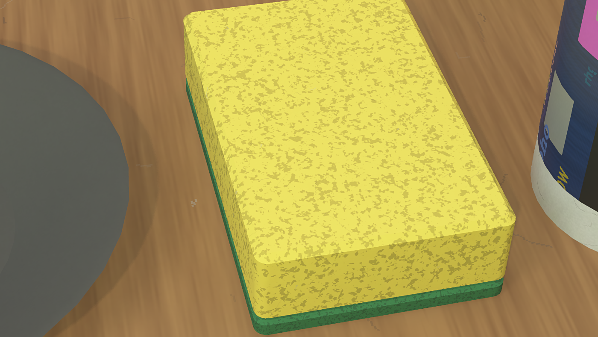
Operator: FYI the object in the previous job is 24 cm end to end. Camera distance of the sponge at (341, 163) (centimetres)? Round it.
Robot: 37 cm.
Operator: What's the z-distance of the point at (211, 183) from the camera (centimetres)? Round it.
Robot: 41 cm.
